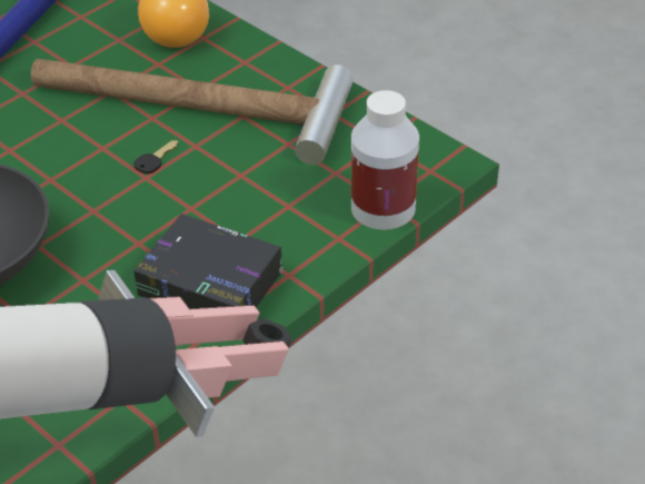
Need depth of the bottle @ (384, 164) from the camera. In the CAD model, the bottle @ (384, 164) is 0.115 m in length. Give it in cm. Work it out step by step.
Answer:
Actual size = 11.5 cm (from the question)
Edges: (385, 90), (385, 228)
Size in the image = 228 - 90 = 138 px
Focal length ≈ 1260 px
Distance from the camera = focal length · actual size / size in the image = 1260 · 11.5 / 138 = 105.0 cm
